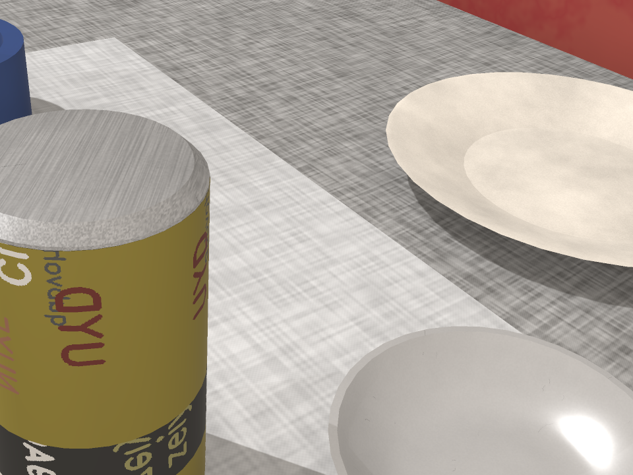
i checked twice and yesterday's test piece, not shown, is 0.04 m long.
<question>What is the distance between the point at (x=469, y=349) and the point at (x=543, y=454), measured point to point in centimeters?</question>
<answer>4.6 cm</answer>
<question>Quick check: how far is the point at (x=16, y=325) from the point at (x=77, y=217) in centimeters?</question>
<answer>3.3 cm</answer>
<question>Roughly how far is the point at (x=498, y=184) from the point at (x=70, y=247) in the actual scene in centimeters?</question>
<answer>31.8 cm</answer>
